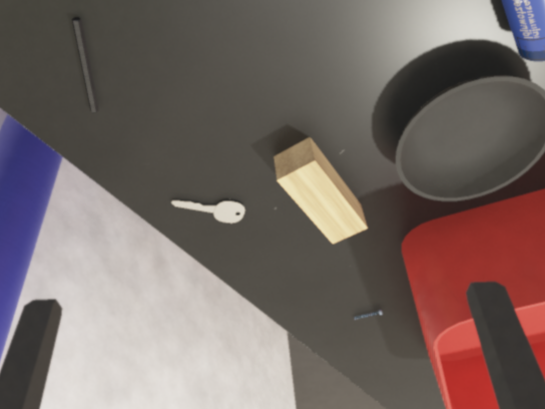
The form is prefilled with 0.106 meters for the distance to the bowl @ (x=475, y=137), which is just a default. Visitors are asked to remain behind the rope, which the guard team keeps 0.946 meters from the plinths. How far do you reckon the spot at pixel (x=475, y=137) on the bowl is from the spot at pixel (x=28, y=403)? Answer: 0.321 meters
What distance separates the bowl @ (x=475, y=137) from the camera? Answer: 0.351 meters
